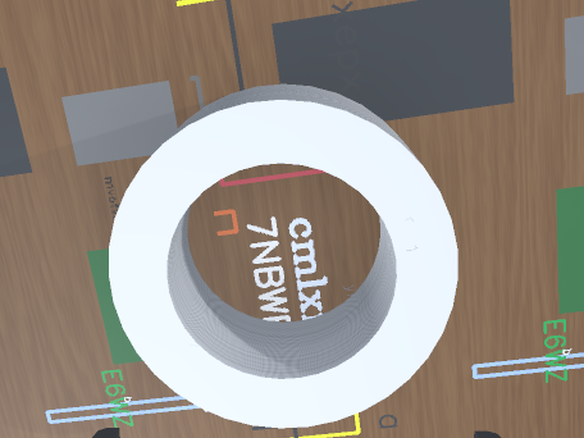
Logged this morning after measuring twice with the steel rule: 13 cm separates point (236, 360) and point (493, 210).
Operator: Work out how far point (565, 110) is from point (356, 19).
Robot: Straight-line distance, point (565, 110) to point (356, 19): 9 cm.
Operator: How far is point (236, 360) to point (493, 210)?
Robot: From point (236, 360) to point (493, 210) it is 13 cm.
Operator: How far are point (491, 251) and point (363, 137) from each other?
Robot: Going straight from point (491, 251) to point (363, 137) covers 10 cm.
